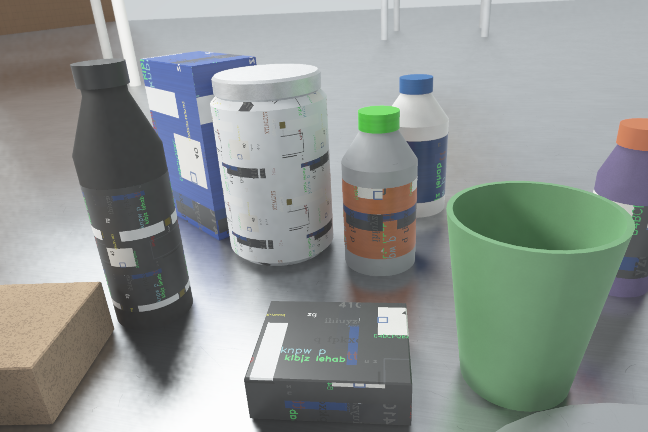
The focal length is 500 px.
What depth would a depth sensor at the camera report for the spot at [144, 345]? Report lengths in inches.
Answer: 12.7 in.
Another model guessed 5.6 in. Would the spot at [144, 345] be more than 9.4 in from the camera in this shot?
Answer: Yes.
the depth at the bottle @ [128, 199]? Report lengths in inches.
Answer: 11.8 in.
